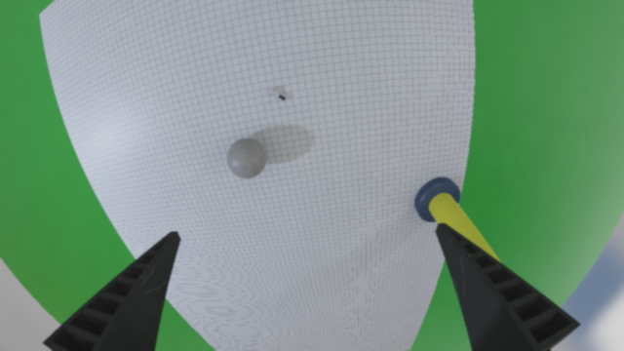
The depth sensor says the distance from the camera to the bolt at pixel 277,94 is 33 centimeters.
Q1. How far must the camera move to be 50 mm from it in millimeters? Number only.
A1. 280

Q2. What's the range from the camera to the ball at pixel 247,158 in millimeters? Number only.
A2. 323

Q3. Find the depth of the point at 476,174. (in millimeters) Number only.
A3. 1187

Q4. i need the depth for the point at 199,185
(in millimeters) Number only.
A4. 400

